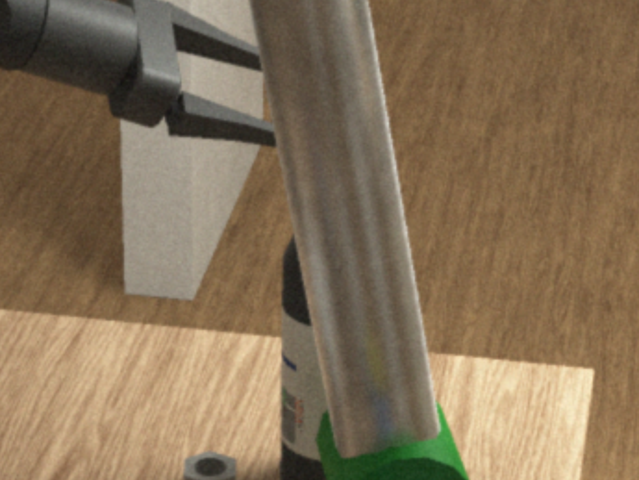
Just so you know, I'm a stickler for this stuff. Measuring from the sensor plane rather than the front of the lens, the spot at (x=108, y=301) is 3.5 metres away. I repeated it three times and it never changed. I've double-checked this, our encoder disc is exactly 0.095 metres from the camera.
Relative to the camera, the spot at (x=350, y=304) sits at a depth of 1.54 metres.
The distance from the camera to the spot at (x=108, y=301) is 3.5 metres.
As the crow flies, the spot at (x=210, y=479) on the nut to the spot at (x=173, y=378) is 0.18 metres.
